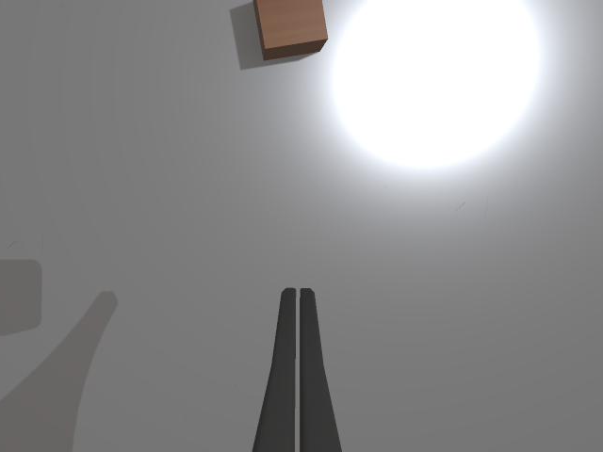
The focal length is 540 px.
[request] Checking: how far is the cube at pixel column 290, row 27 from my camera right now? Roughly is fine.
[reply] 10 inches, roughly.
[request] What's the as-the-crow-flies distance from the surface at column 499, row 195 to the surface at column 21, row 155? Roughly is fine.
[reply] Estimated: 10 inches.
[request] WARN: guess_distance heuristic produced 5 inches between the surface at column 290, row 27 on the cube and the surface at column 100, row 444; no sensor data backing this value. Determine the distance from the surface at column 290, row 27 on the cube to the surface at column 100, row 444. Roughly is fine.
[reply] Just about 9 inches.
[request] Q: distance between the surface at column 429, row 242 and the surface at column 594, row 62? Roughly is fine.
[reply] Approximately 5 inches.
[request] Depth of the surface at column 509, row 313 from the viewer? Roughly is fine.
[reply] 12 inches or so.
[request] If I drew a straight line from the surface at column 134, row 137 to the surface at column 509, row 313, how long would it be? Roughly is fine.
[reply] Roughly 9 inches in a straight line.
